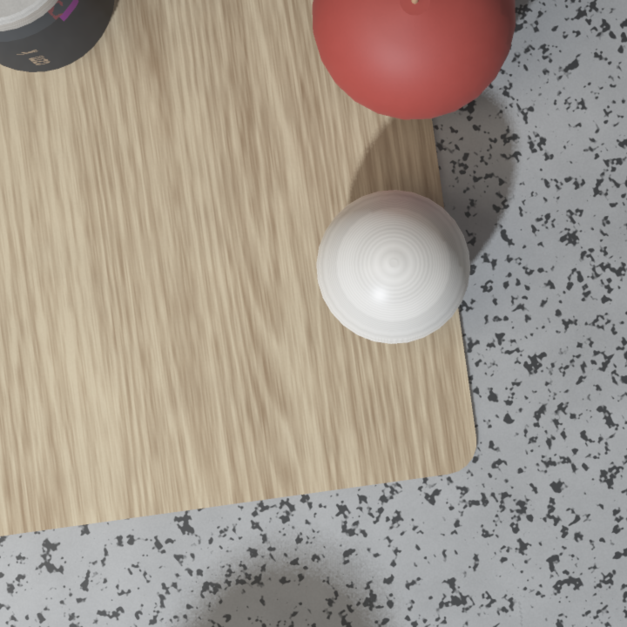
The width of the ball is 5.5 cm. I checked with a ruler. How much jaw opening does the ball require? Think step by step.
Real size: about 5.5 cm (your figure)
So the width is 5.5 cm.
